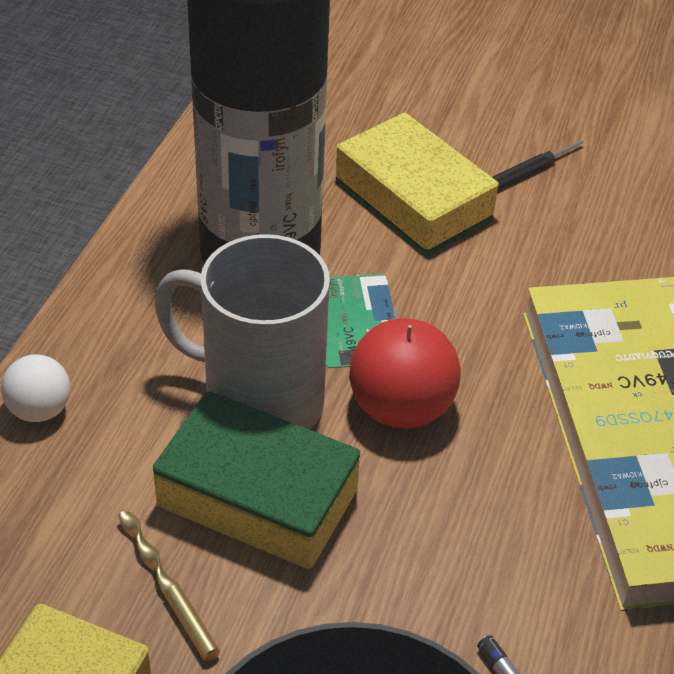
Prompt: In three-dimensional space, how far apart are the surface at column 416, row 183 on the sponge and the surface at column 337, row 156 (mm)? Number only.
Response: 71

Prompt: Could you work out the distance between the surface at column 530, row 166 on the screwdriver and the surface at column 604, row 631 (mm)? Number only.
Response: 405

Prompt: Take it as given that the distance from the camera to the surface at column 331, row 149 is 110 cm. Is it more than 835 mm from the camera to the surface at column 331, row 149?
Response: Yes

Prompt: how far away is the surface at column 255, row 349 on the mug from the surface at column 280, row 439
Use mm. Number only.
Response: 61

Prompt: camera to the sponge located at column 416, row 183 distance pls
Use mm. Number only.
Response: 1013

